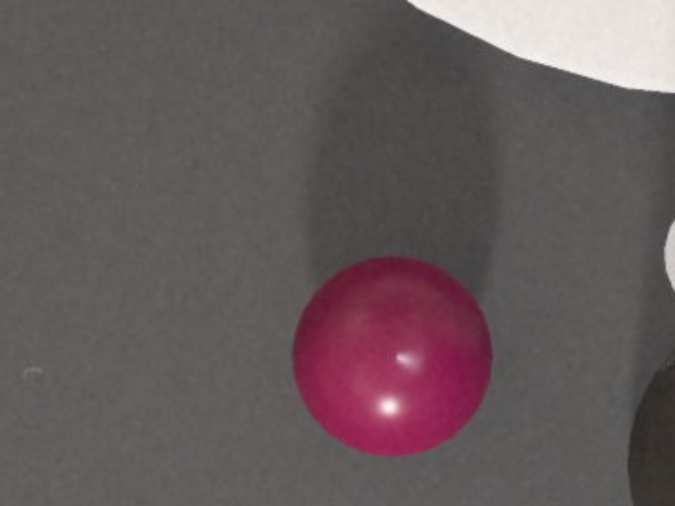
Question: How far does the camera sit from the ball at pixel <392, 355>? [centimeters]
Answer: 38.3 centimeters

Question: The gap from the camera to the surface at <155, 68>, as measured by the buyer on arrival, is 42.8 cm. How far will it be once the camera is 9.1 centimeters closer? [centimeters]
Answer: 33.7 centimeters

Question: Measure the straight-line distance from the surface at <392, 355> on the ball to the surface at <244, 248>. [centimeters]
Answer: 5.6 centimeters

